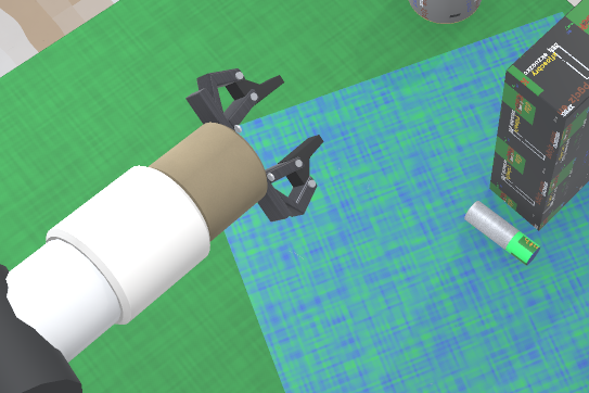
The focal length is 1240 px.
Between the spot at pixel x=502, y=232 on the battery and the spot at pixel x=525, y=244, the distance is 2 cm.
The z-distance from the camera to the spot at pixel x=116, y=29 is 122 cm.
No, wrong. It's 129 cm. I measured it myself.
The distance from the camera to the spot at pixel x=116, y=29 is 129 cm.
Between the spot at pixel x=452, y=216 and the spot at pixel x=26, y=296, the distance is 57 cm.
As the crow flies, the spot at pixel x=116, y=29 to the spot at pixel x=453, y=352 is 48 cm.
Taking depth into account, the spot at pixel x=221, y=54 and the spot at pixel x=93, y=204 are 57 cm apart.
